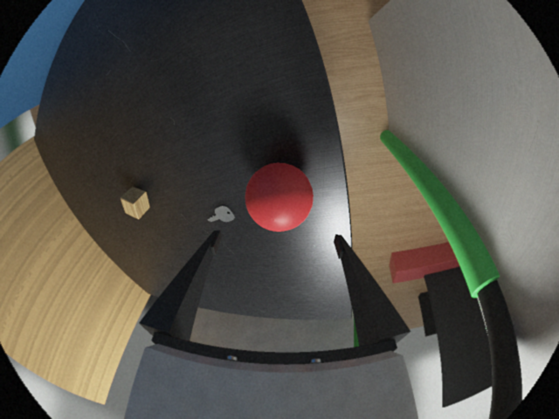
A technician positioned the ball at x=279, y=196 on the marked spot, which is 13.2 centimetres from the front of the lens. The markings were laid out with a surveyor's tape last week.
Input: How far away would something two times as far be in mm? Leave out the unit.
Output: 264
